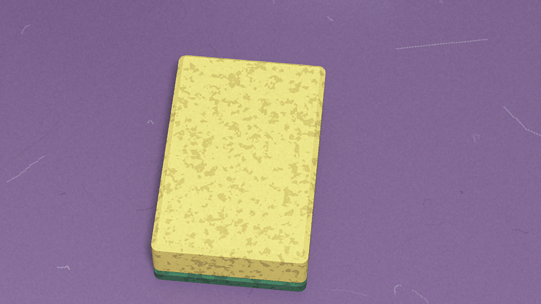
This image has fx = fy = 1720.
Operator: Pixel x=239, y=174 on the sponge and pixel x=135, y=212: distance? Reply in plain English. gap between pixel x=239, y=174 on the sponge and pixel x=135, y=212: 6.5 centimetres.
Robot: The vector from pixel x=239, y=174 on the sponge to pixel x=135, y=212 has a length of 6.5 centimetres.
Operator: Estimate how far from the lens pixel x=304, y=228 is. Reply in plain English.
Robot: Pixel x=304, y=228 has a depth from the camera of 86.3 centimetres.
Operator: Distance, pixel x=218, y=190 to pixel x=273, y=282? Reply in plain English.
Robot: The 3D distance between pixel x=218, y=190 and pixel x=273, y=282 comes to 5.5 centimetres.
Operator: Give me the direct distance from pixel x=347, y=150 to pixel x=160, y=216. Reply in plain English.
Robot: A straight line from pixel x=347, y=150 to pixel x=160, y=216 would be 12.1 centimetres long.
